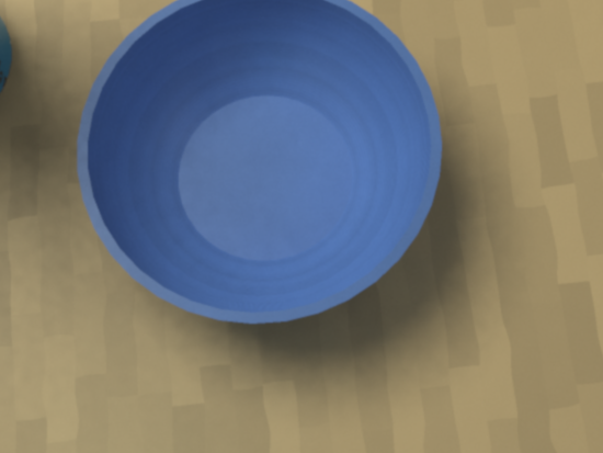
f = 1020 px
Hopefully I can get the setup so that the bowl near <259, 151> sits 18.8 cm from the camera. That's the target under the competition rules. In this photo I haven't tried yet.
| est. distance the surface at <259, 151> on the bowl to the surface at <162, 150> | 3 cm. |
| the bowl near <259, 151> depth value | 31.7 cm. |
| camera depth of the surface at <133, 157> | 30.7 cm. |
